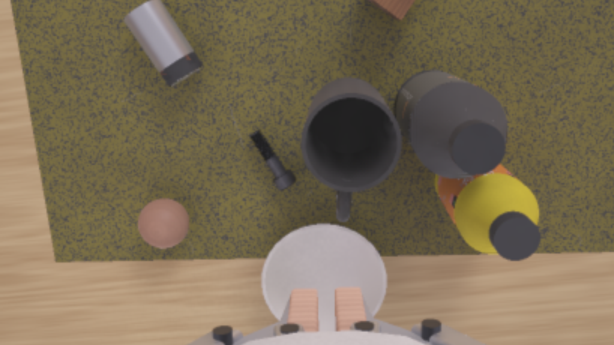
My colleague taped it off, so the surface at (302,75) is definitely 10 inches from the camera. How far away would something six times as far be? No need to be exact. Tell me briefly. Going by the figure you gave, it's 60 inches.
